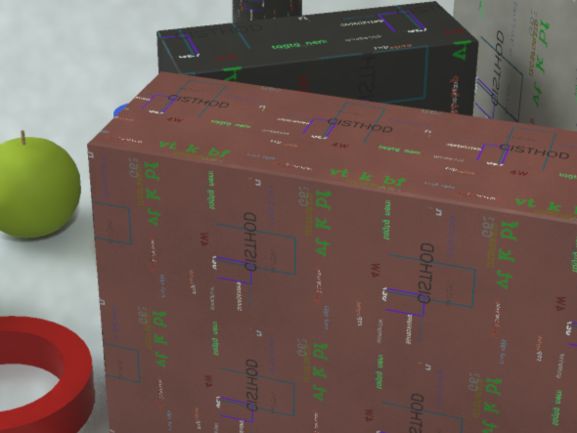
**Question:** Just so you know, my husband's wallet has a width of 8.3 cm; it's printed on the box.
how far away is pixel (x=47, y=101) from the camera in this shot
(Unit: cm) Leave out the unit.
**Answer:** 110.9

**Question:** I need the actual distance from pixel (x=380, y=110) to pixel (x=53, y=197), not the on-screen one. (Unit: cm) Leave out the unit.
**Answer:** 48.4

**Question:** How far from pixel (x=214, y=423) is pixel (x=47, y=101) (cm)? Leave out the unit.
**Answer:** 69.2

